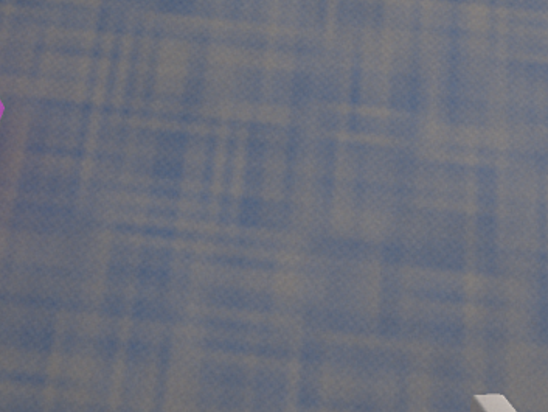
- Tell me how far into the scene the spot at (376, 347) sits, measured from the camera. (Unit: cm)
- About 19.7 cm
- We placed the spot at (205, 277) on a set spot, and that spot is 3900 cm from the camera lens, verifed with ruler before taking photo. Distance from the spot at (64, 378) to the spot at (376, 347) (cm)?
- About 6.8 cm
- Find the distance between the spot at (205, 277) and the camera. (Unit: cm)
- It looks closer to 19.8 cm, so I'd double-check that 3900 cm.
